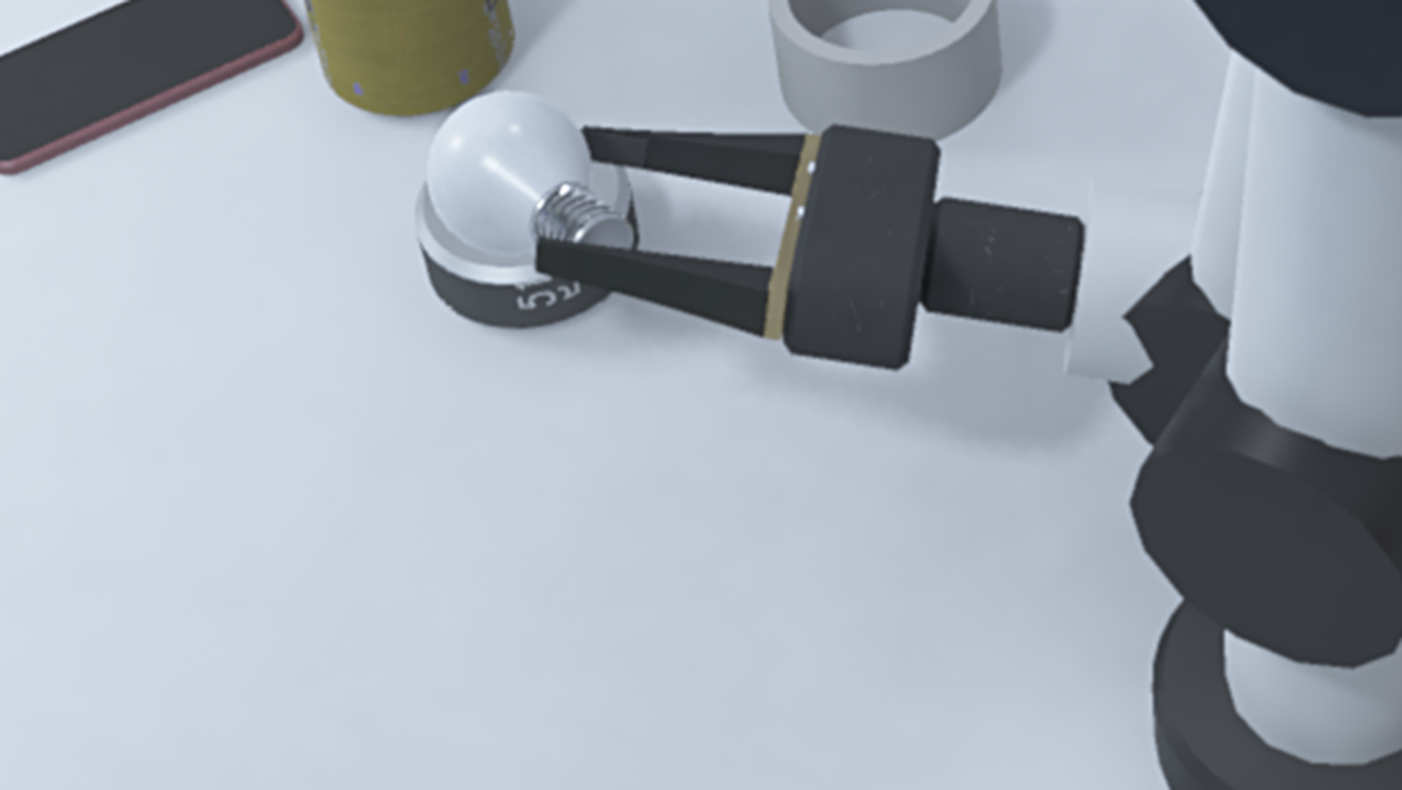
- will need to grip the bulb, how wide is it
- 57 millimetres.
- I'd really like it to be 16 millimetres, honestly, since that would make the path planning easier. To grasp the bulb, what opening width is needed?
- 57 millimetres.
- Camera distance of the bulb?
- 1119 millimetres.
